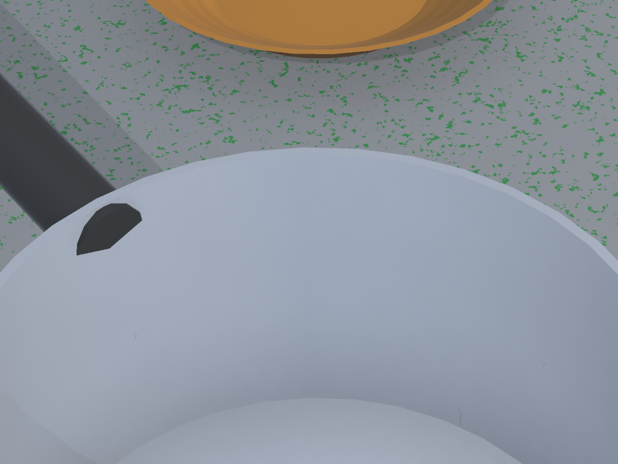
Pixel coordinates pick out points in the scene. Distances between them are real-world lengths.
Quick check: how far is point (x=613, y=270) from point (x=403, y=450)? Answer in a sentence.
Measured point to point, point (x=613, y=270) and point (x=403, y=450) are 106mm apart.
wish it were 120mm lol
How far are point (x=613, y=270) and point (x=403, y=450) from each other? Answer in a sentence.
The straight-line distance between point (x=613, y=270) and point (x=403, y=450) is 106mm.
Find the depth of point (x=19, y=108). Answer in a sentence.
Along the camera's viewing axis, point (x=19, y=108) is 451mm out.
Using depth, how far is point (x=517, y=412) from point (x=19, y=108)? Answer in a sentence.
Going straight from point (x=517, y=412) to point (x=19, y=108) covers 164mm.
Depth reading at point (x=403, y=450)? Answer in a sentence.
The distance from the camera to point (x=403, y=450) is 484mm.
